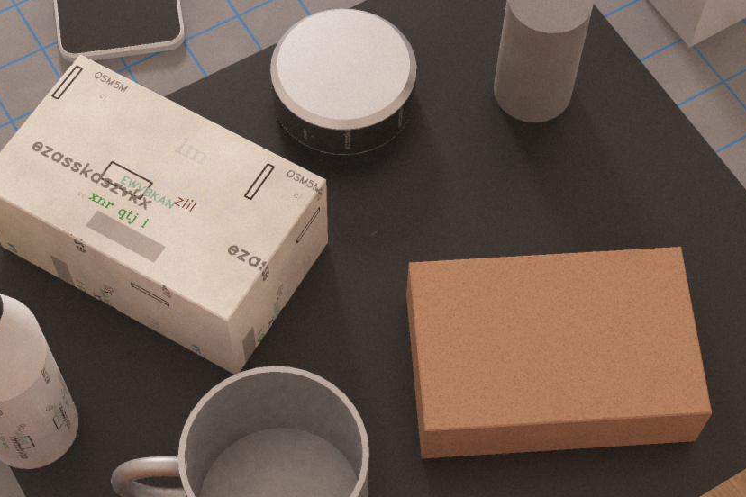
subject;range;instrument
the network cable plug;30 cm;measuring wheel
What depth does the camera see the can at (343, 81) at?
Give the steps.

Actual size ~ 8.3 cm
Edges: (271, 81), (415, 81)
Apparent size = 415 - 271 = 144 px
Focal length ~ 1450 px
Distance from the camera = focal length * actual size / apparent size = 1450 * 8.3 / 144 = 83.6 cm
